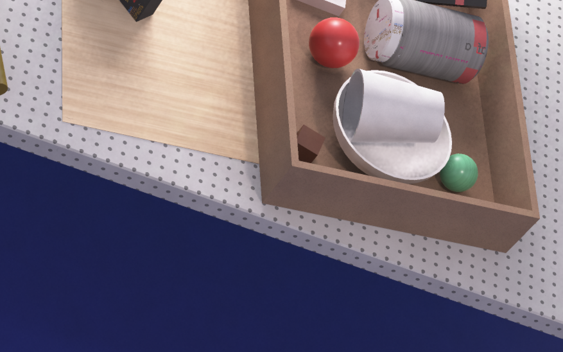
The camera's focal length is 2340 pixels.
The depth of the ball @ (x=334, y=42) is 260 centimetres.
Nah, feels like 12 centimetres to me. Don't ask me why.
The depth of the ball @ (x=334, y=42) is 260 centimetres.
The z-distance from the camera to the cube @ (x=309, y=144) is 253 centimetres.
